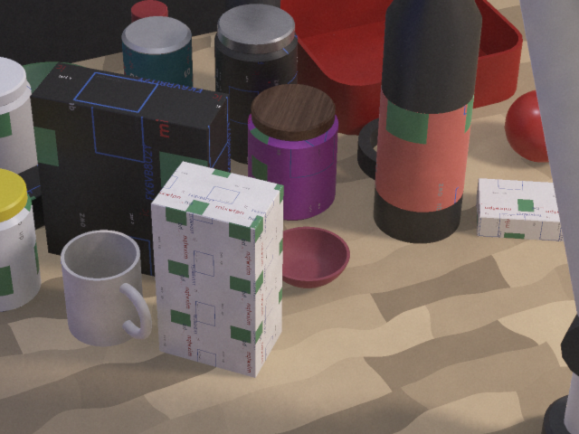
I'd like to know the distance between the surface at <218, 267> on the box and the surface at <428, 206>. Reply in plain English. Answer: The surface at <218, 267> on the box and the surface at <428, 206> are 0.27 metres apart.
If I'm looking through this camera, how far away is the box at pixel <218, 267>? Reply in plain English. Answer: In camera coordinates, the box at pixel <218, 267> has a depth of 1.22 metres.
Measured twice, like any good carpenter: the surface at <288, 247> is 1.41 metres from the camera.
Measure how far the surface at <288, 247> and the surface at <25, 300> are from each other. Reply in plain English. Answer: As the crow flies, the surface at <288, 247> to the surface at <25, 300> is 0.26 metres.
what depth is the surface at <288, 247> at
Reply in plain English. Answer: The distance from the camera to the surface at <288, 247> is 1.41 metres.
